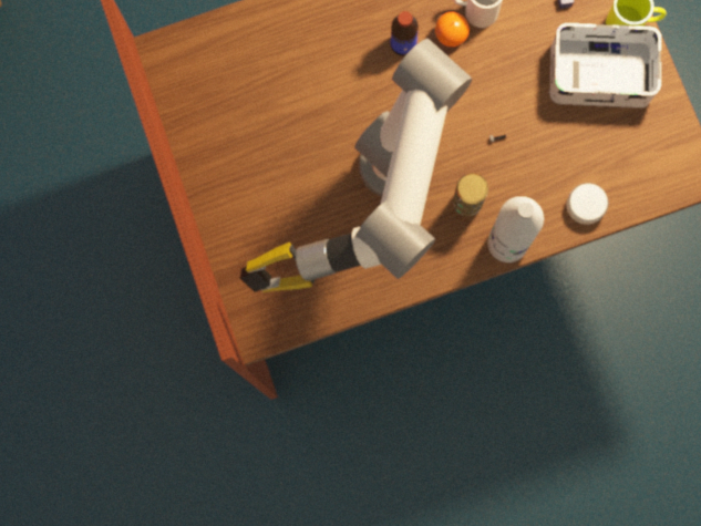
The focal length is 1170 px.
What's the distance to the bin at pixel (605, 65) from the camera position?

2.6 m

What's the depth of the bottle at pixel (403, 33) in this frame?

2.5 m

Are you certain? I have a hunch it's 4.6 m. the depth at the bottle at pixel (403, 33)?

2.5 m

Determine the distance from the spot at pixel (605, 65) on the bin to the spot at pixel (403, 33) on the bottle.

0.5 m

